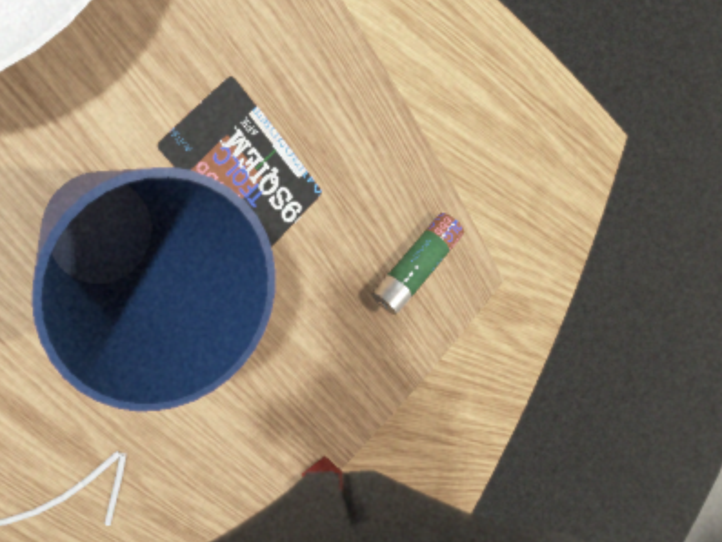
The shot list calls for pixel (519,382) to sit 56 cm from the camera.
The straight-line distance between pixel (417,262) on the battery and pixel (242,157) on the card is 12.8 cm.
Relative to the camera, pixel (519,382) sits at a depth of 49.7 cm.
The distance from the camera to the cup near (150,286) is 25.9 cm.
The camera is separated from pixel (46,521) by 28.3 cm.
